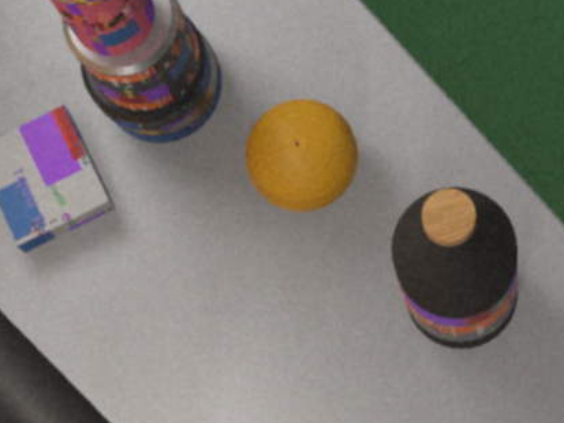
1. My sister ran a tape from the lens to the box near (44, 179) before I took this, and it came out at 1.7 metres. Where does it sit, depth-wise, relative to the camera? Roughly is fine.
1.7 metres
